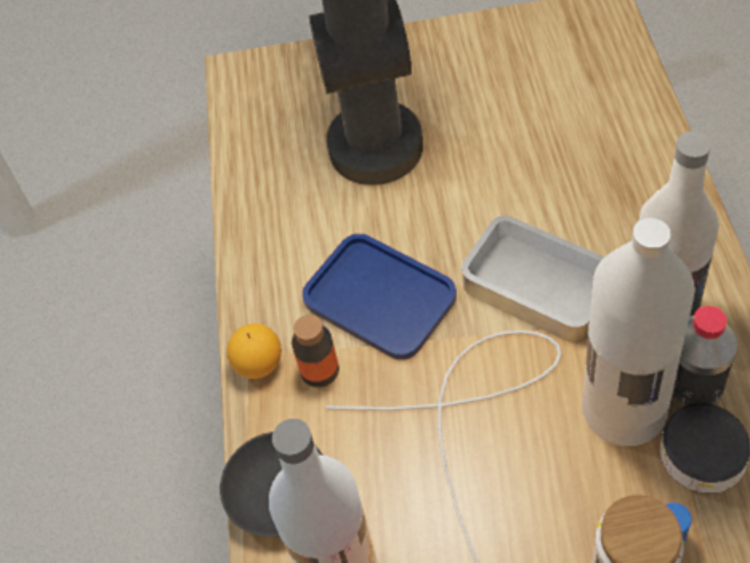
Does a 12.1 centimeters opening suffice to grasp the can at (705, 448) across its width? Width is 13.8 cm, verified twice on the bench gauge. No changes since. no
